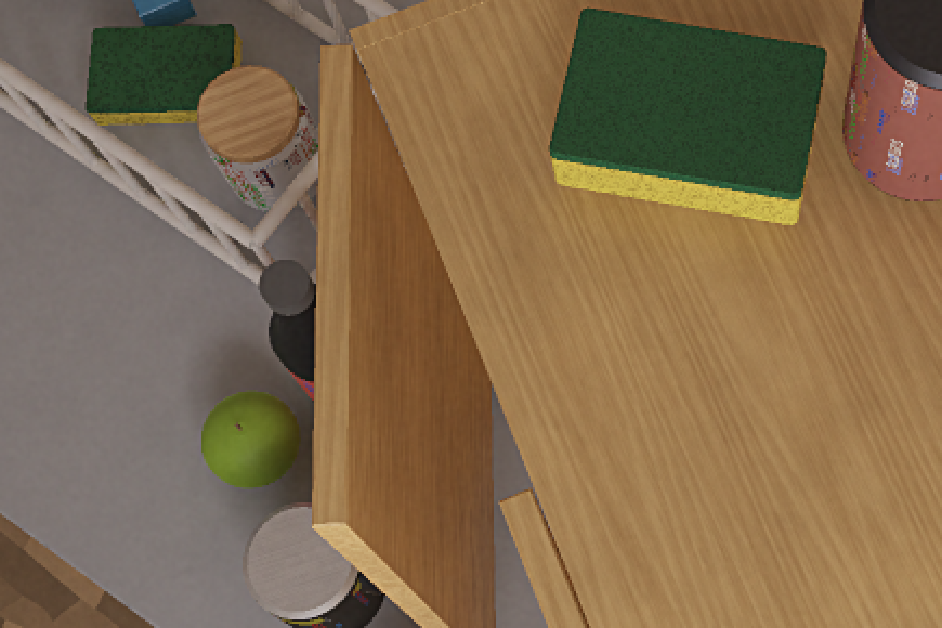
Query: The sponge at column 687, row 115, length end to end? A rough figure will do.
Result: 10 centimeters.
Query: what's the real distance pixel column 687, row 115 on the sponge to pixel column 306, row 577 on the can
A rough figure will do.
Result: 54 centimeters.
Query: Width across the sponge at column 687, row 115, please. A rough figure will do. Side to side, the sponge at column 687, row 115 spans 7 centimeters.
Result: 7 centimeters.
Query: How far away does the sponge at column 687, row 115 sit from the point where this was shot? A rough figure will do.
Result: 71 centimeters.
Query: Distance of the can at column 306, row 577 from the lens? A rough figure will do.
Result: 109 centimeters.
